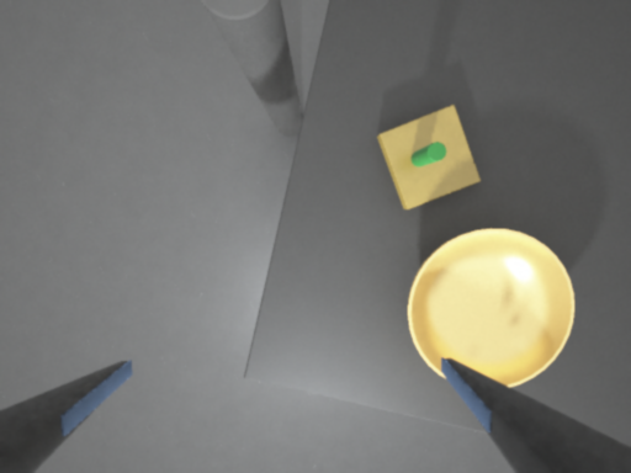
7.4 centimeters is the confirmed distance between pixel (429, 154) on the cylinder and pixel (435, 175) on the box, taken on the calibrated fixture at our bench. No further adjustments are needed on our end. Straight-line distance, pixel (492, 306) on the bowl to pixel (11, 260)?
146.3 centimeters

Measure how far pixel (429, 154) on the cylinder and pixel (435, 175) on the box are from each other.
7.4 centimeters

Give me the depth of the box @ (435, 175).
43.7 centimeters

